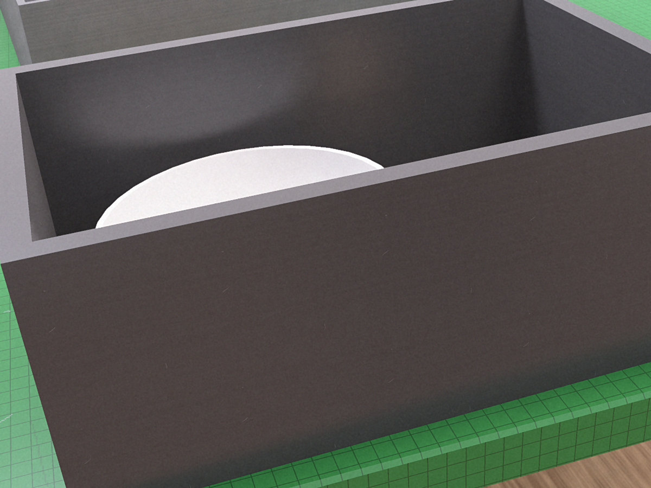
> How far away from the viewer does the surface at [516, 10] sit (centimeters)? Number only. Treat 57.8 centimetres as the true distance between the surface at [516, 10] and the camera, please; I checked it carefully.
57.8
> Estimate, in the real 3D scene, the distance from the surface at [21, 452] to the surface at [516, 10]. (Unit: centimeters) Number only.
38.4
